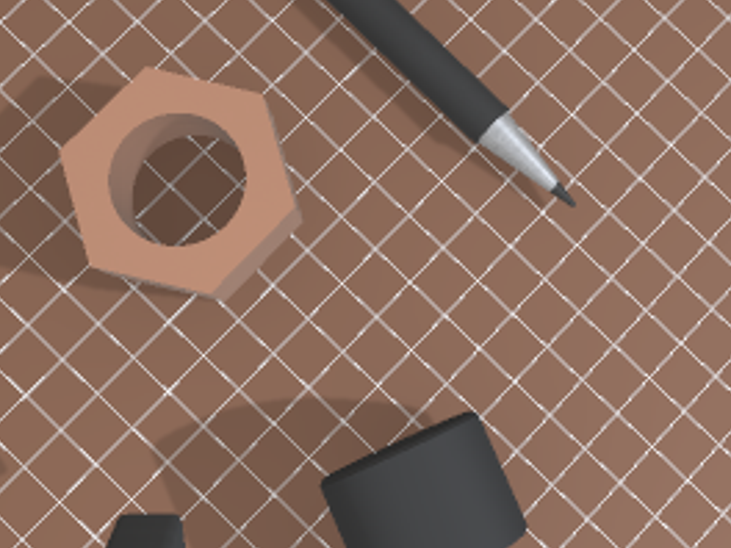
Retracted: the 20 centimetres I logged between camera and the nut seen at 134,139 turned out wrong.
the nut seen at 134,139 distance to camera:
24 centimetres
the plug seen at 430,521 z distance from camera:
21 centimetres
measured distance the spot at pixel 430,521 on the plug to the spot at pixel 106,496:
7 centimetres
